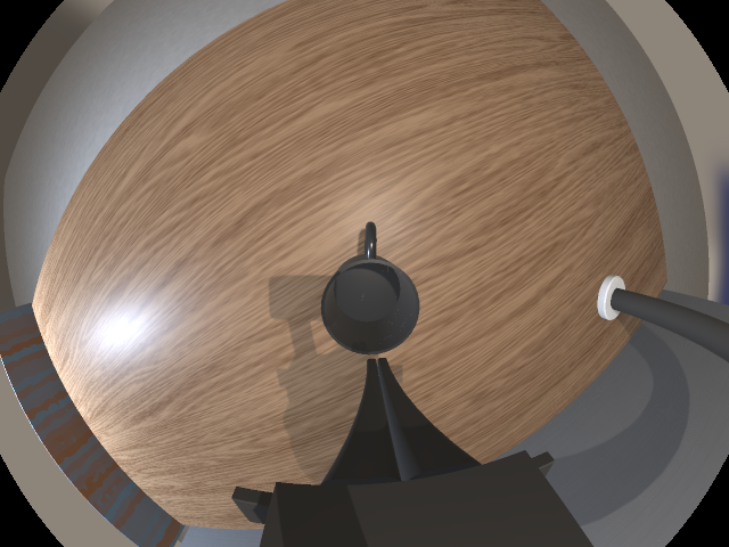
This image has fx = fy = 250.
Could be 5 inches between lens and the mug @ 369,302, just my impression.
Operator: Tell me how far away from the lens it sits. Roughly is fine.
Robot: About 13 inches
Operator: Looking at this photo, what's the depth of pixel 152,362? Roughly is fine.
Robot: About 13 inches
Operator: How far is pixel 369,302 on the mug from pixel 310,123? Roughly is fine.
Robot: About 10 inches
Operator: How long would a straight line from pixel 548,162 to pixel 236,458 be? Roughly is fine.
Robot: About 31 inches
